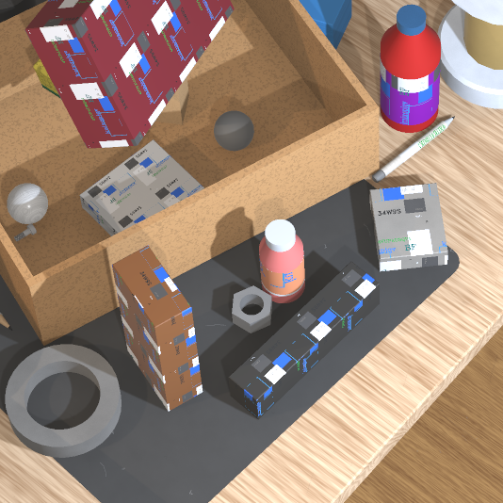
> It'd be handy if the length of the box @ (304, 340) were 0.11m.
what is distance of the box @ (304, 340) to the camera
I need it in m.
2.33m
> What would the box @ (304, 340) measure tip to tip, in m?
0.19m
